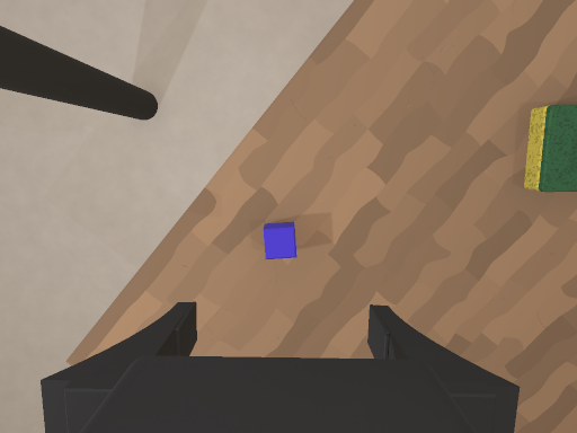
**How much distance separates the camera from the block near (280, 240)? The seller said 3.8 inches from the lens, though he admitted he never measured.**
About 11.6 inches.

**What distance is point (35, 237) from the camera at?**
About 47.9 inches.

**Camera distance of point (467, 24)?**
About 11.5 inches.

